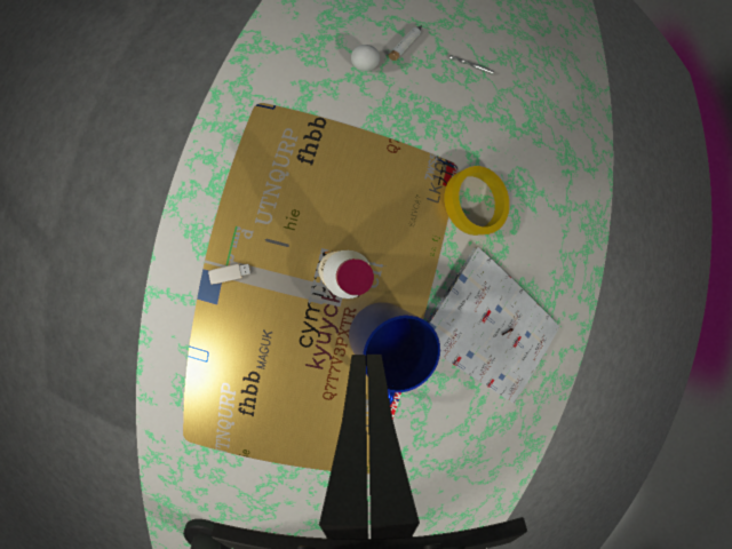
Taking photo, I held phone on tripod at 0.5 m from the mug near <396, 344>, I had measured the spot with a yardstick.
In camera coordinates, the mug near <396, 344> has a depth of 0.5 m.
